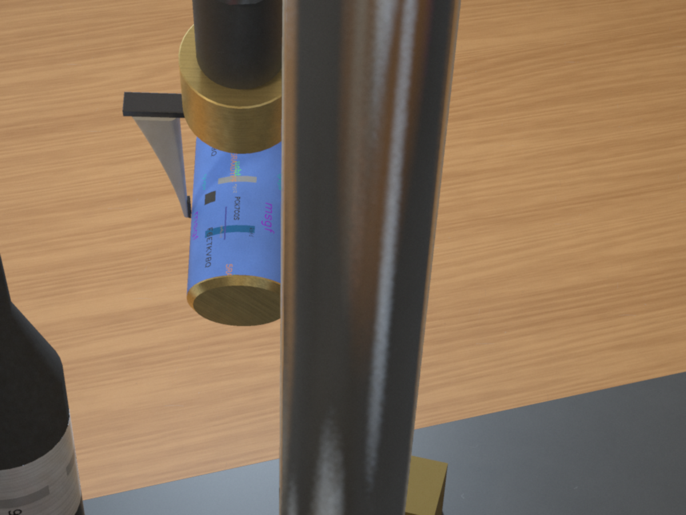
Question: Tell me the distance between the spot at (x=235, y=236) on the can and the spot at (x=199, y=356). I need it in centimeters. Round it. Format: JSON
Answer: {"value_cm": 114}

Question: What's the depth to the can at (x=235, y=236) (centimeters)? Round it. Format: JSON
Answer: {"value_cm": 79}

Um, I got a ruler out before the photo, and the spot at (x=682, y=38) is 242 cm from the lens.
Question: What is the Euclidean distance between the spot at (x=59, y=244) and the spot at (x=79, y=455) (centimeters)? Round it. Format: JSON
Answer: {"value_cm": 41}

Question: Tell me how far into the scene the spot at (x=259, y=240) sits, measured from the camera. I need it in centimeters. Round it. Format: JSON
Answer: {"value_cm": 72}

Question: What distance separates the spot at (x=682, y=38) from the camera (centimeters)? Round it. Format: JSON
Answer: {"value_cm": 242}

